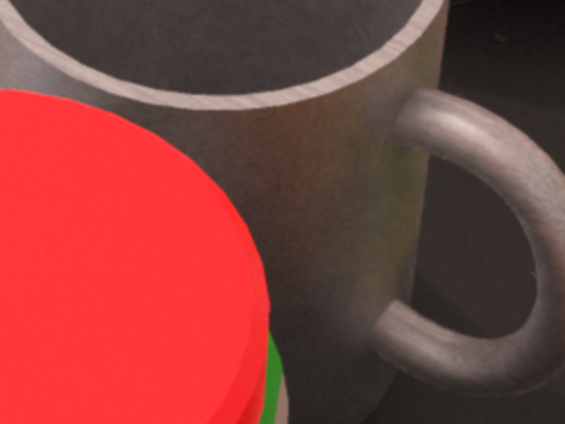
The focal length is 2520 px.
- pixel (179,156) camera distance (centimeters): 29
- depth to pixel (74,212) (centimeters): 29
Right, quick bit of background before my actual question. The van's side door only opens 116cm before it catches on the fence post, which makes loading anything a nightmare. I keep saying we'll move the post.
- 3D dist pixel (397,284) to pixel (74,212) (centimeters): 16
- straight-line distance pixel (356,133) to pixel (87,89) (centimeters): 4
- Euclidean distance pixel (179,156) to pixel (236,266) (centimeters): 2
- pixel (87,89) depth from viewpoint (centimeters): 38
